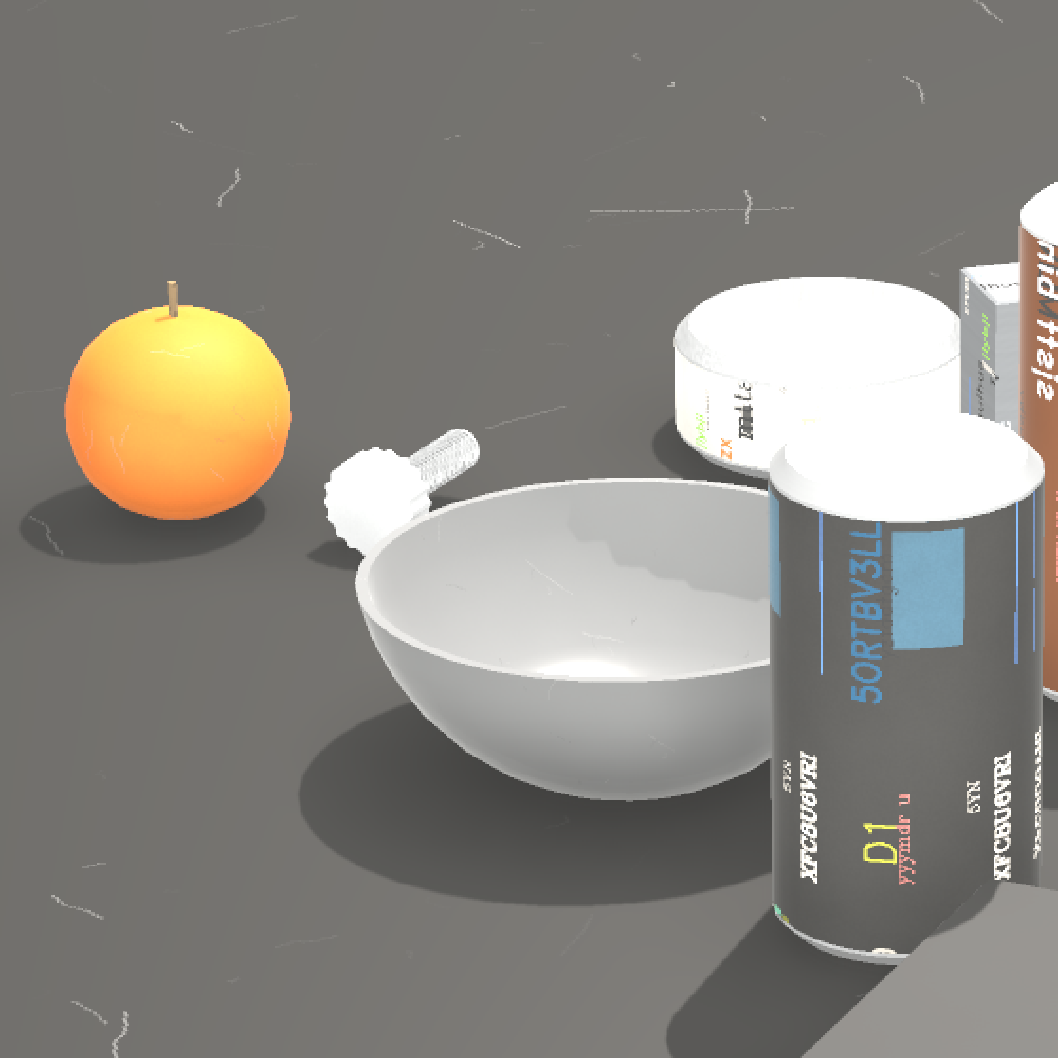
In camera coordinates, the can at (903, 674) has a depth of 157 centimeters.
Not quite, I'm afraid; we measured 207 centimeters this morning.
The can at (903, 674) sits 207 centimeters from the camera.
